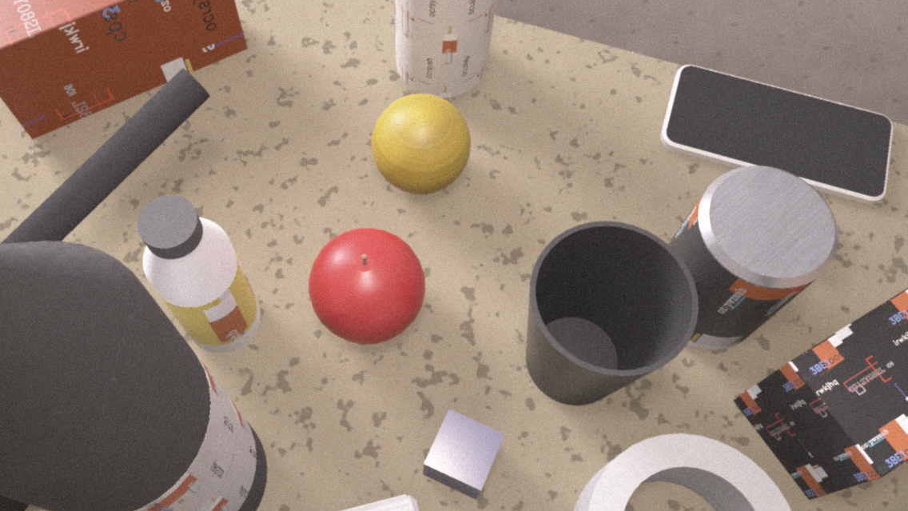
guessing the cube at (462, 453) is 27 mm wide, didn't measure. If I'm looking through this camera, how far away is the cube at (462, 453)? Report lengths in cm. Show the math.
Physical span: about 3.4 cm
Edges: (434, 441), (490, 466)
Apparent span = sqrt((490 - 434)^2 + (466 - 441)^2) = 61 px
Focal length: about 800 px
Distance from the camera = focal length * physical span / apparent span = 800 * 3.4 / 61 = 44.6 cm
